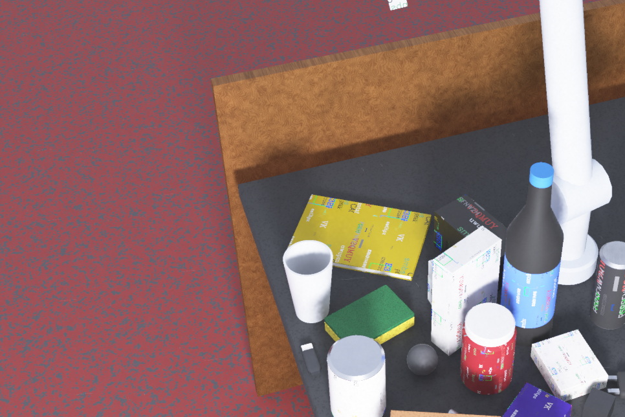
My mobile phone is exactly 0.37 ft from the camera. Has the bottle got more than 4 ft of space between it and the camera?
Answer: yep
